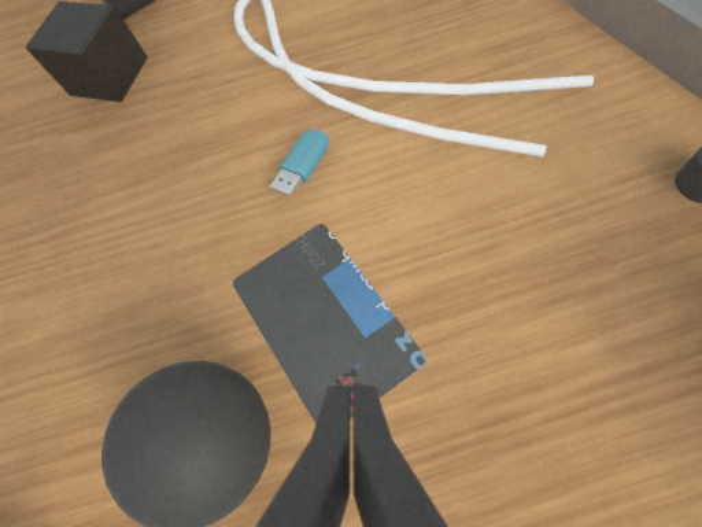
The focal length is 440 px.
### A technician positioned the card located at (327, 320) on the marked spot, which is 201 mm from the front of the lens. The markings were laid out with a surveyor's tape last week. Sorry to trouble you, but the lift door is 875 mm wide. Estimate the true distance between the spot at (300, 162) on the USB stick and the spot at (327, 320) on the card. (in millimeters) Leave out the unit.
84

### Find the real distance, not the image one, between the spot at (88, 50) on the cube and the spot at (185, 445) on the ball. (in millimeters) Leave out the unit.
227

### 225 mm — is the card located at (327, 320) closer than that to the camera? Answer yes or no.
Yes.

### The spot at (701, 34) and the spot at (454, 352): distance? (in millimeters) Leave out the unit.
190

